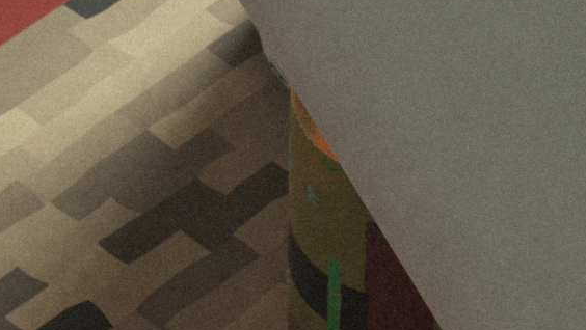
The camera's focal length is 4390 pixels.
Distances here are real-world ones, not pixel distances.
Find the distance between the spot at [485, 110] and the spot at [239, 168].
Approximately 21.4 in
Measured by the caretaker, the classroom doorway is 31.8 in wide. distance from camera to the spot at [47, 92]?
Approximately 40.9 in
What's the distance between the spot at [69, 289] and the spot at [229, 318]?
Approximately 1.5 in
